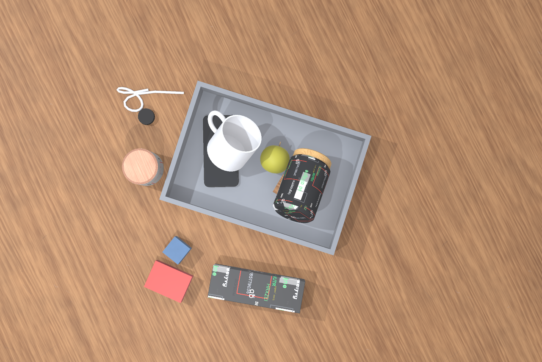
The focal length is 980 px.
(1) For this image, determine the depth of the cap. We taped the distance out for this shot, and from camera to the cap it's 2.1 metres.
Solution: 2.1 metres, going by the figure you gave.
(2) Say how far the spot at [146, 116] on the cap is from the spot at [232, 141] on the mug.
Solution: It comes to 0.19 metres.
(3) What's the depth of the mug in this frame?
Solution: 2.09 metres from the camera.
